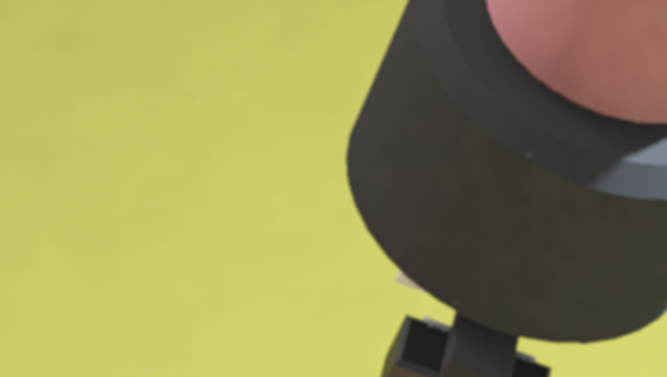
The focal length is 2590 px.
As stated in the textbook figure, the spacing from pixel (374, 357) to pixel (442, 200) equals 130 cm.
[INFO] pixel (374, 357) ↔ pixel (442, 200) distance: 130 cm
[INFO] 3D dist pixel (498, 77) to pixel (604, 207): 3.5 cm
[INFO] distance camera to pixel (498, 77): 53.7 cm
